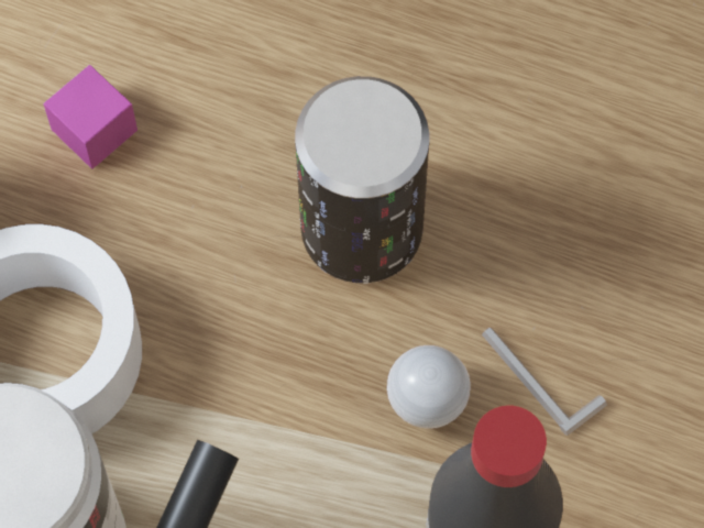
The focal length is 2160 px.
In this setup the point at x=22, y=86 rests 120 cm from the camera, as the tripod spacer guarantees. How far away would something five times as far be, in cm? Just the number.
600
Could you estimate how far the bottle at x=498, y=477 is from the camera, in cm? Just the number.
88
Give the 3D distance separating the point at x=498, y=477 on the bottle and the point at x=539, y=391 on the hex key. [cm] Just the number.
25
